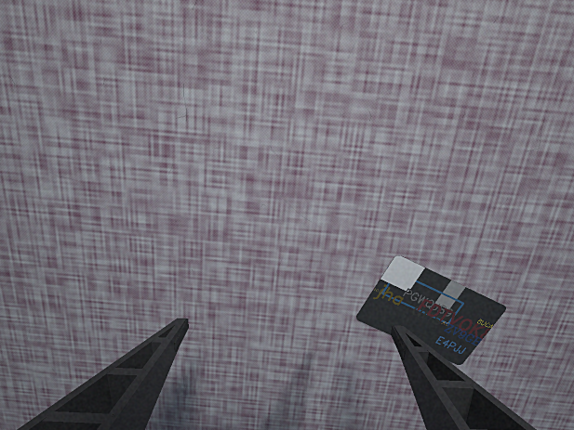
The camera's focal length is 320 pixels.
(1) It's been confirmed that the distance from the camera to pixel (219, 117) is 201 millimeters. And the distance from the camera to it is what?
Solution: 201 millimeters.
